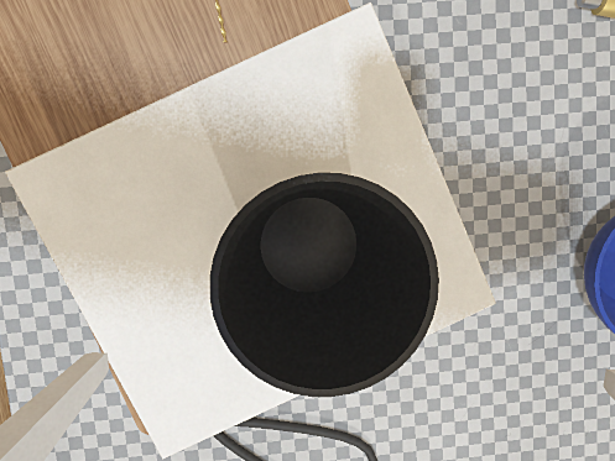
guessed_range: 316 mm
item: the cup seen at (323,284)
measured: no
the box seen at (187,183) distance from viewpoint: 243 mm
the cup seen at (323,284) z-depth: 252 mm
